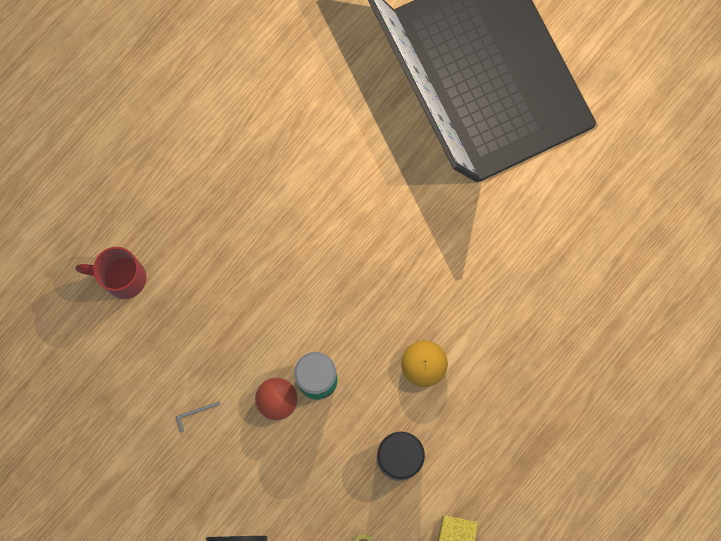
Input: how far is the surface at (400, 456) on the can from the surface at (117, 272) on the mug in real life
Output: approx. 0.57 m
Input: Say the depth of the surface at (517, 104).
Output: approx. 2.39 m
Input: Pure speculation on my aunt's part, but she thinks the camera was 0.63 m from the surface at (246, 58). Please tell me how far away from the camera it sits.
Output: approx. 2.42 m
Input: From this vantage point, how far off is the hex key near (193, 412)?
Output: approx. 2.31 m
